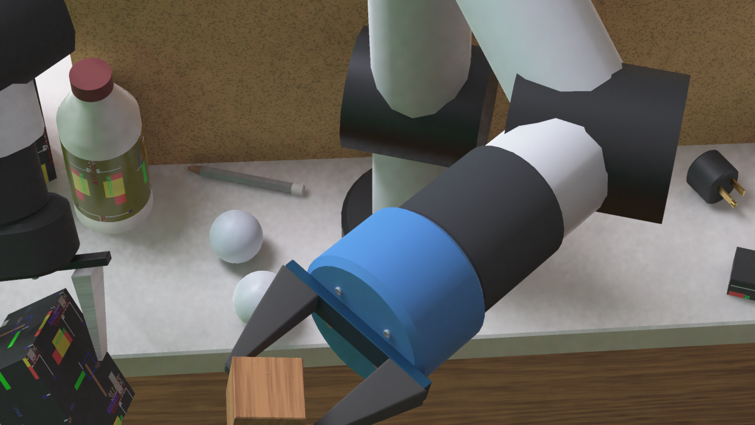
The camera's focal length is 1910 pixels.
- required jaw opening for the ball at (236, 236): 3.9 cm
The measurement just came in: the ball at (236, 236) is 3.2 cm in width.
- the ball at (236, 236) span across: 3.2 cm
